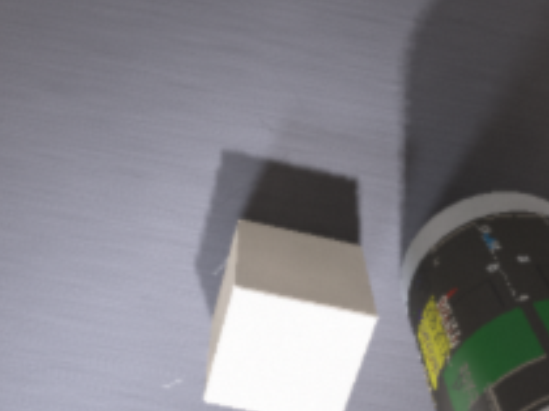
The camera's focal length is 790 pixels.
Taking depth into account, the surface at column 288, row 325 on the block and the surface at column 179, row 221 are 6 cm apart.
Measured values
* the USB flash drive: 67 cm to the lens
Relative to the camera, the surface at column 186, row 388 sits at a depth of 32 cm.
